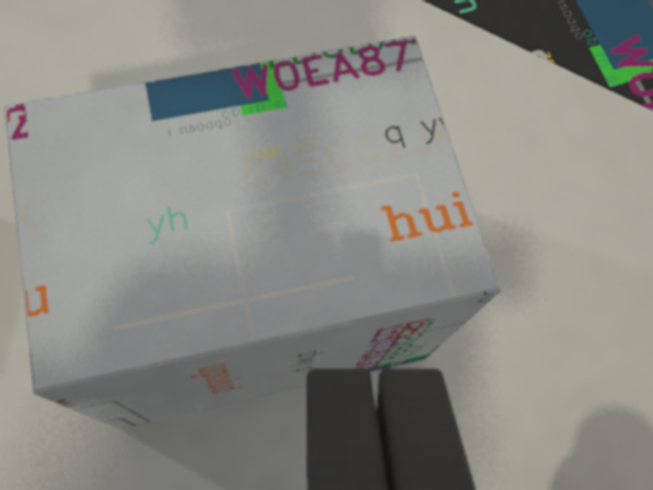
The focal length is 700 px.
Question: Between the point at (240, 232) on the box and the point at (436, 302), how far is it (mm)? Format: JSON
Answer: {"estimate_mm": 50}

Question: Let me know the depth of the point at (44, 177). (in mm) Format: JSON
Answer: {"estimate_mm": 170}

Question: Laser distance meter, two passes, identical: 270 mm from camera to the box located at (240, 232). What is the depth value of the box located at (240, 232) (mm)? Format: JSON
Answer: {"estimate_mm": 270}

